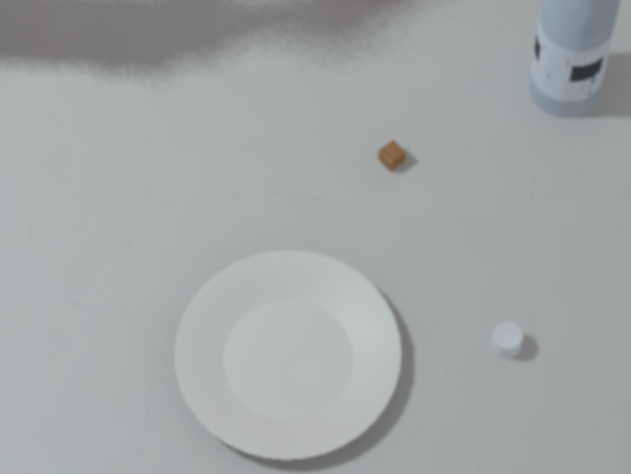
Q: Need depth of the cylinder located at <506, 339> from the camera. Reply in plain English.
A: Looks like 2.28m.
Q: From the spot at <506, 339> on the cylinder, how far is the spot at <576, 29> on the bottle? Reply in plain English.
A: It's about 0.36m.
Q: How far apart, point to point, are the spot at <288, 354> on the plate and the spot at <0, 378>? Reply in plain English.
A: They're about 0.33m apart.
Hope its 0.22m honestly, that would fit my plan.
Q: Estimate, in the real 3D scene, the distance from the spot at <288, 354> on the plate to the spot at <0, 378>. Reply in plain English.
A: I'd say 0.33m.
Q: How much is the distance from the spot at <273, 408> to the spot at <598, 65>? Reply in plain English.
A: About 0.56m.
